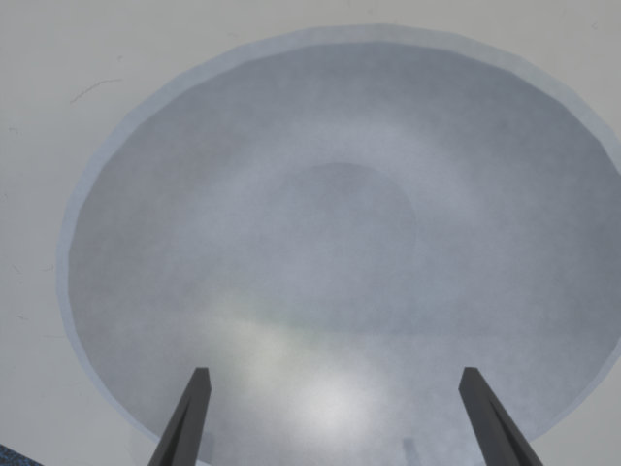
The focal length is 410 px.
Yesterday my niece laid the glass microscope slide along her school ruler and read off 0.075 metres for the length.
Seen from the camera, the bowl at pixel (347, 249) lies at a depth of 0.165 metres.
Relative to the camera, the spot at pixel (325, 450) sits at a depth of 0.162 metres.
